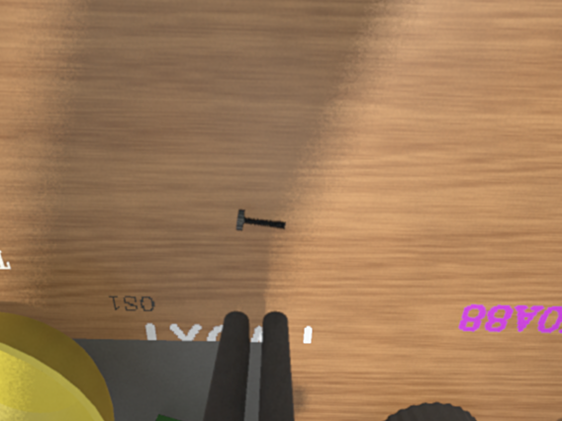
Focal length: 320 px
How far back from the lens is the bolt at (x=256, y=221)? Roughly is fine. about 10 centimetres
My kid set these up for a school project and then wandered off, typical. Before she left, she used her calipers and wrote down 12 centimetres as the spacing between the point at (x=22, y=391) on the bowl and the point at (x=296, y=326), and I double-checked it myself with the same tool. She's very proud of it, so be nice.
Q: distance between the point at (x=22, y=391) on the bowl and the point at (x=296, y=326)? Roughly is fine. 12 centimetres
